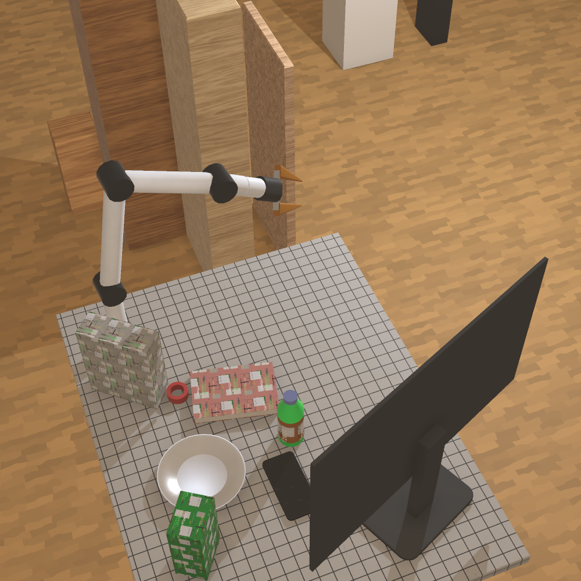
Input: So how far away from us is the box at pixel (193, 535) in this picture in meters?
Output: 1.75
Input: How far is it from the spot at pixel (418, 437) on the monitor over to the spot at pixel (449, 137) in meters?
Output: 2.54
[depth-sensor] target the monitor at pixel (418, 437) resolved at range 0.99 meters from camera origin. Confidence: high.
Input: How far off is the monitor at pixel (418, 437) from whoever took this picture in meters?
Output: 0.99
